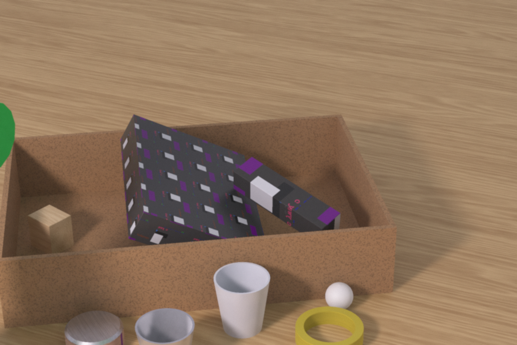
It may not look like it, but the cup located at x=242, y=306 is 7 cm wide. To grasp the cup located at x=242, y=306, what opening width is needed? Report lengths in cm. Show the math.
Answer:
True span = 7.0 cm (your figure)
There's nothing to calculate: the width is 7.0 cm.
